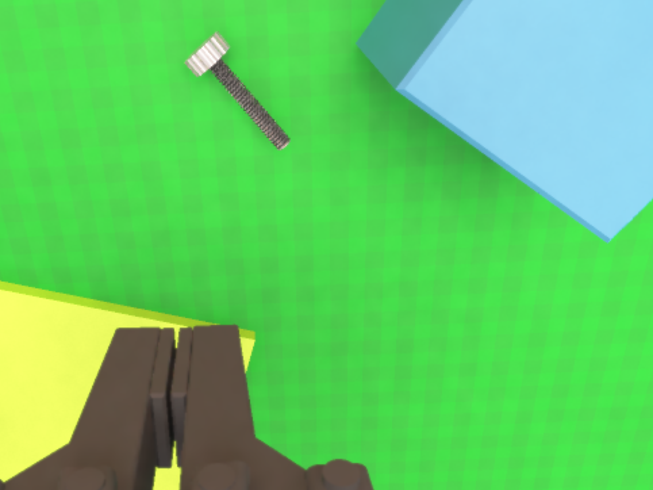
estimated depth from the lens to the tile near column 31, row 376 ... 207 mm
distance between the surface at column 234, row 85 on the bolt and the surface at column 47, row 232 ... 75 mm
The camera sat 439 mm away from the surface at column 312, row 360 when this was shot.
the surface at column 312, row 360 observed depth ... 439 mm
